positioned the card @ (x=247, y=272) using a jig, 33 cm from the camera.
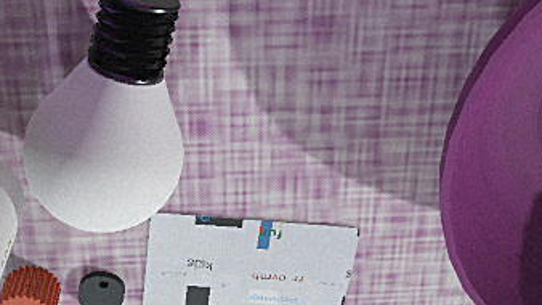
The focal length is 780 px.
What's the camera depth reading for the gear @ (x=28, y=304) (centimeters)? 30.4 cm.
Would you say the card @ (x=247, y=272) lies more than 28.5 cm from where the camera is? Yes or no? Yes.
